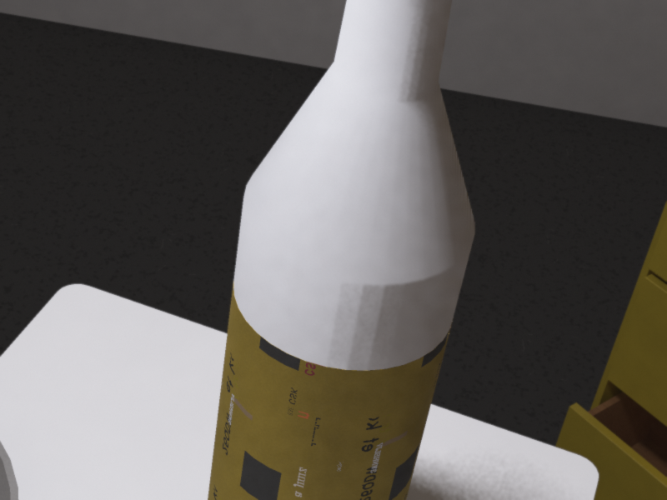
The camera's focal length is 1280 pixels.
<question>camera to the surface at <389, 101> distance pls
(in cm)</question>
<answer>37.4 cm</answer>
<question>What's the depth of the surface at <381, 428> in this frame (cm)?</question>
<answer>43.1 cm</answer>
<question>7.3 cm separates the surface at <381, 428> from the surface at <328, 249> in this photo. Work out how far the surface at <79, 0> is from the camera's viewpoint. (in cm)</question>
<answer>251.1 cm</answer>
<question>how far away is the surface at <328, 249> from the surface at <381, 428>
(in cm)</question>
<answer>7.3 cm</answer>
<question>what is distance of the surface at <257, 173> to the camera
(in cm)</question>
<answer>39 cm</answer>
